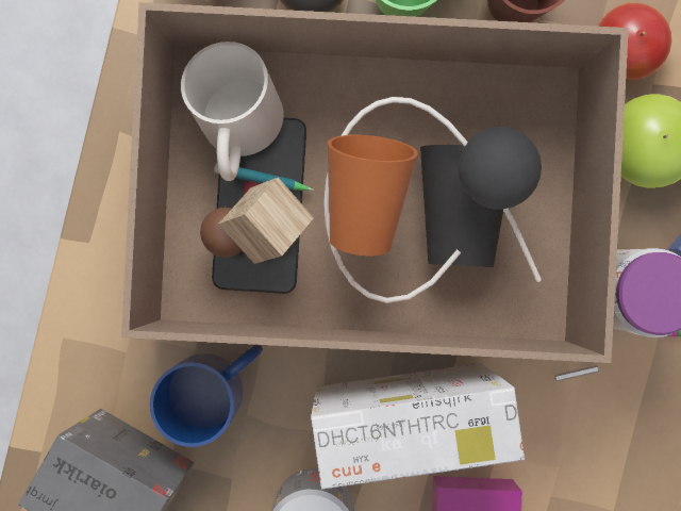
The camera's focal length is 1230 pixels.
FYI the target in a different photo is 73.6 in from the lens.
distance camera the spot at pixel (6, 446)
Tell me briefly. 69.2 in, roughly.
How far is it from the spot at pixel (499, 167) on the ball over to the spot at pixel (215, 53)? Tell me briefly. Straight line: 10.6 in.
